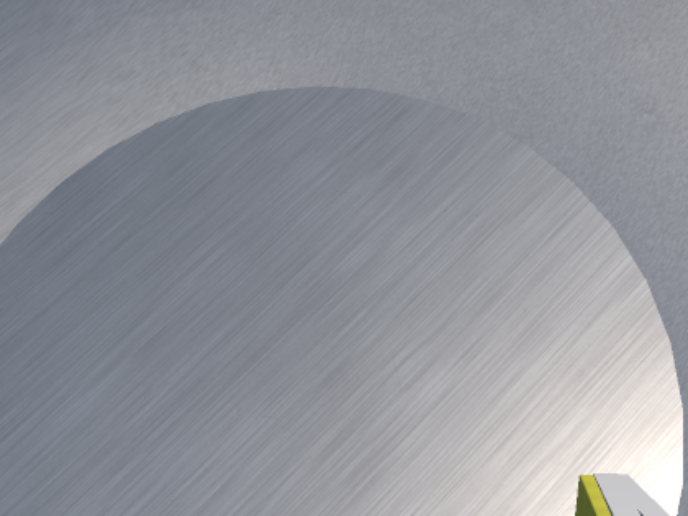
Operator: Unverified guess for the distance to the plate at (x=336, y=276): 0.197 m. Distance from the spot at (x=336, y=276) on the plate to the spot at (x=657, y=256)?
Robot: 0.061 m.
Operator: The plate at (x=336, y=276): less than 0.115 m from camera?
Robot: No.
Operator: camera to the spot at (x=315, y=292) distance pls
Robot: 0.171 m.
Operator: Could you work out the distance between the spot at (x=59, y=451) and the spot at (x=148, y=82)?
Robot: 0.085 m.
